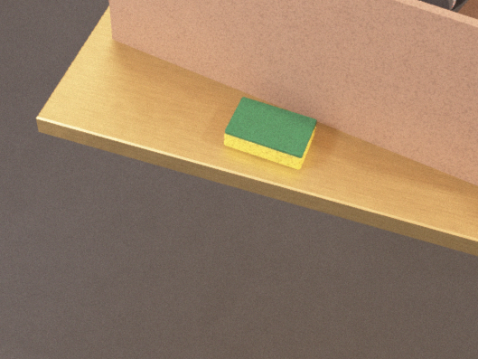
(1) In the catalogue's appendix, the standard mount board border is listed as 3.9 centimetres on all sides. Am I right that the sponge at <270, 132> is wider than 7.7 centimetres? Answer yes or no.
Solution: No
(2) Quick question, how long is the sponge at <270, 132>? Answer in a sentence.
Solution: The true length of the sponge at <270, 132>, not its pixel size, is 9.9 centimetres.
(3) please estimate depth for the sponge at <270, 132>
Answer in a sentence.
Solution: The scene depth at the sponge at <270, 132> is 91.7 centimetres.
